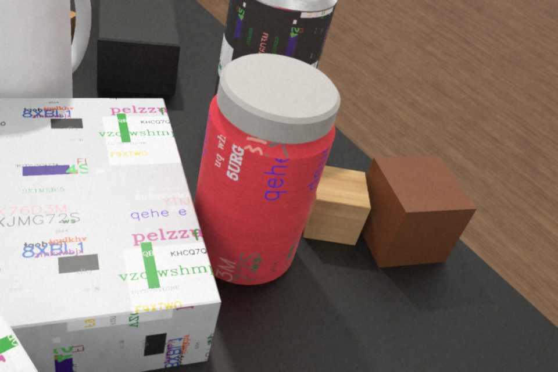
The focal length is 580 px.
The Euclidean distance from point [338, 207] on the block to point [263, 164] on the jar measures 97 mm.
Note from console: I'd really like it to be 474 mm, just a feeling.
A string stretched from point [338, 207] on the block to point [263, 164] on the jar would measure 97 mm.
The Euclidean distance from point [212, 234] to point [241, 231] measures 20 mm.
